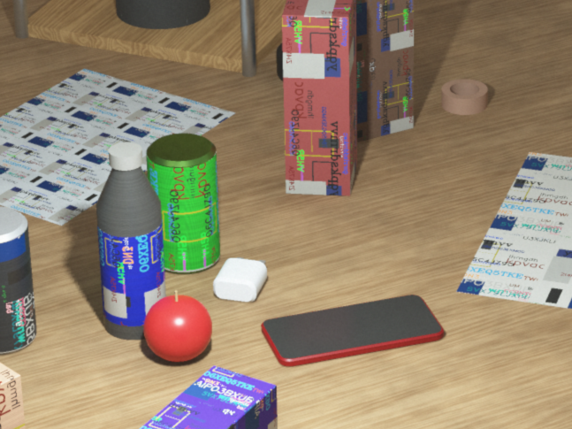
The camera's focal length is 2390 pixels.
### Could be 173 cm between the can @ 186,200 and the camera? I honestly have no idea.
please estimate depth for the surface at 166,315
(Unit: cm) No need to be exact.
212 cm

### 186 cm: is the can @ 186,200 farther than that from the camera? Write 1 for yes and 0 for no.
1

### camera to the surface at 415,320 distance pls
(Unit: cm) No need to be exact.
219 cm

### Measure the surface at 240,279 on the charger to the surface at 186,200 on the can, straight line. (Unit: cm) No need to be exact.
9 cm

